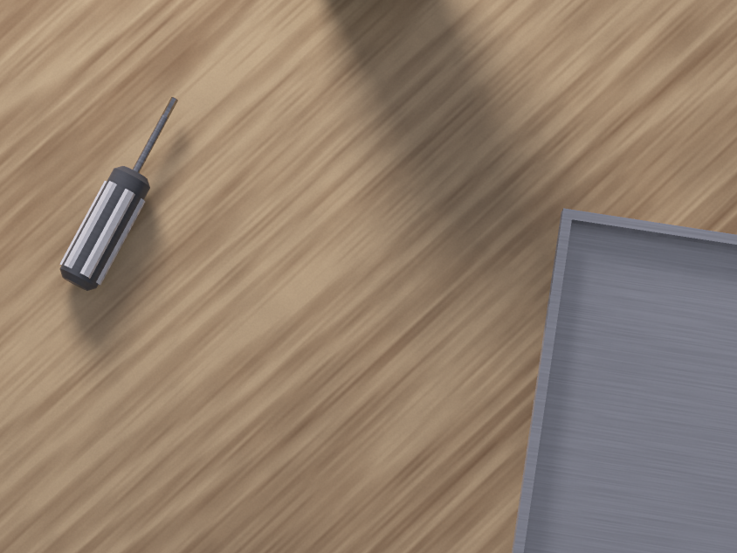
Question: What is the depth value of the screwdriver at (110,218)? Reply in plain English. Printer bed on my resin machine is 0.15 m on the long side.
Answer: Depth: 1.27 m.

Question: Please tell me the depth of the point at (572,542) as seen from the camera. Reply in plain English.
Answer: Its depth is about 1.27 m.

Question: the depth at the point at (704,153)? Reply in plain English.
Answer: 1.3 m, roughly.

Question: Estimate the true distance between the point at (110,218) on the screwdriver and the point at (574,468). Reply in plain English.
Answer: Somewhere around 0.25 m.

